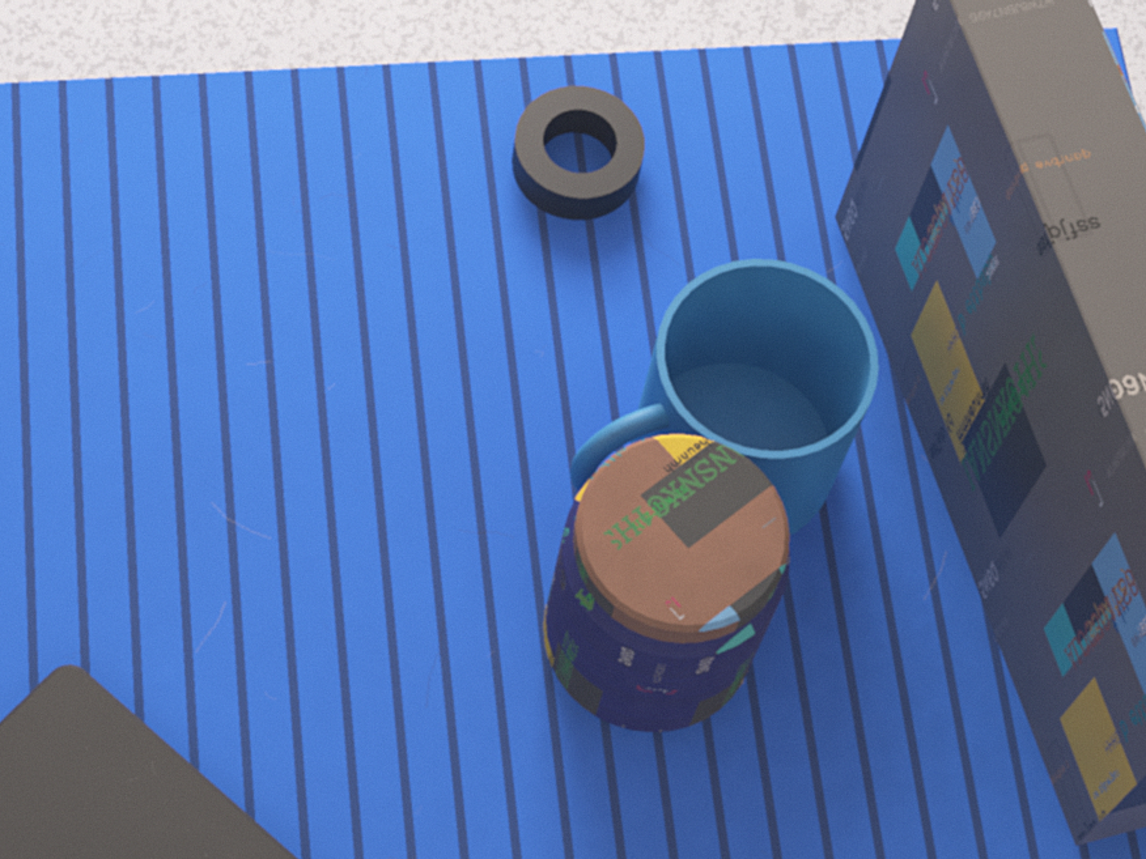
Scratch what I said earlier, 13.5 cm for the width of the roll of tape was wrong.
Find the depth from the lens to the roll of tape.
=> 109.7 cm
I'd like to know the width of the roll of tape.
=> 5.5 cm
